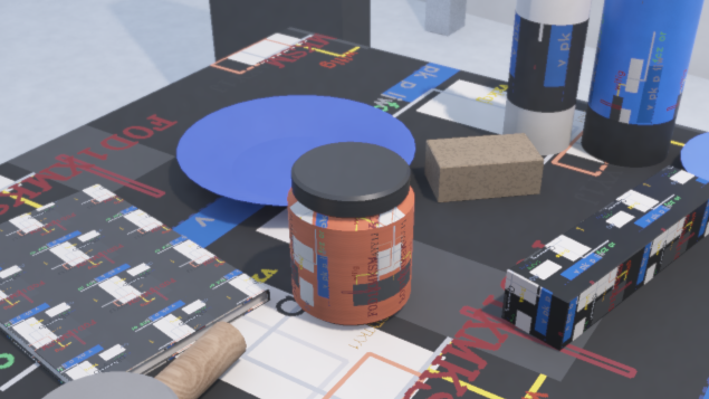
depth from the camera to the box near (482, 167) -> About 65.4 cm.
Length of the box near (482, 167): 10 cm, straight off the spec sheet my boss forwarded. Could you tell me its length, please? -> 10 cm.
